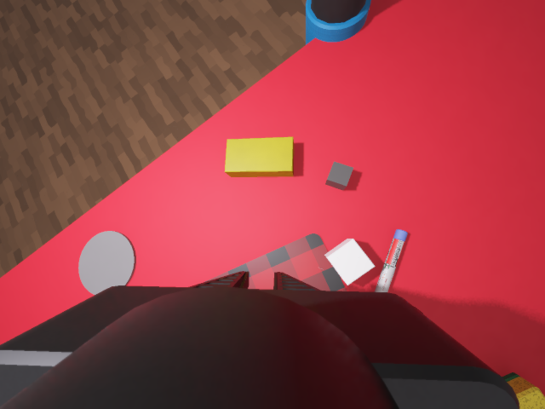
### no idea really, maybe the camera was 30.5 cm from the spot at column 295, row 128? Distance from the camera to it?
About 29.8 cm.

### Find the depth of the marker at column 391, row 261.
24.1 cm, roughly.

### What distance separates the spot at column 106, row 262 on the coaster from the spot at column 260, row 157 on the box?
My estimate is 27.3 cm.

